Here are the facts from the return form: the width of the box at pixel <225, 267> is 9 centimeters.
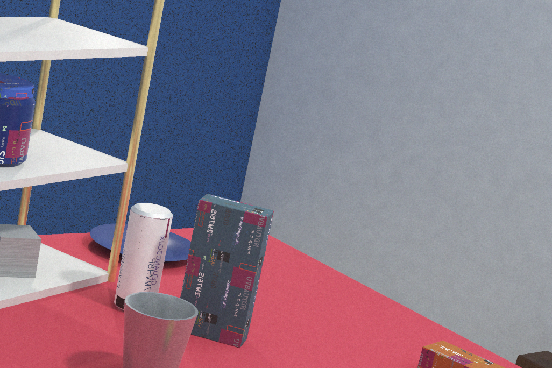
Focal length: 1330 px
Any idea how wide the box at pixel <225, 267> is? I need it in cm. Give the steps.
True size = 9.0 cm (given)
Answer: 9.0 cm
